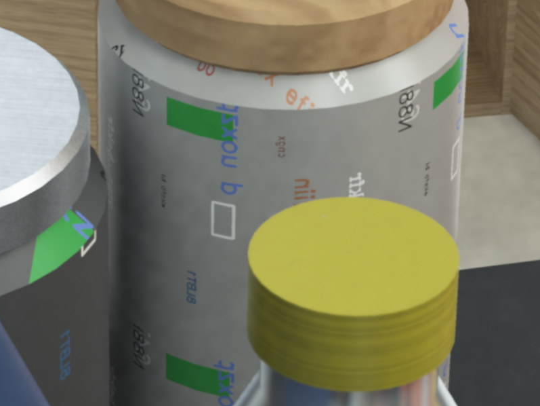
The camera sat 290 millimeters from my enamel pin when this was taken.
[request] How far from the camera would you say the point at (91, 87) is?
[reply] I'd say 2428 millimeters.
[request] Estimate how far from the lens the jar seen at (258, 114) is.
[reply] Roughly 724 millimeters.
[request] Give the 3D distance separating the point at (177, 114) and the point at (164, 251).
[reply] Looks like 35 millimeters.
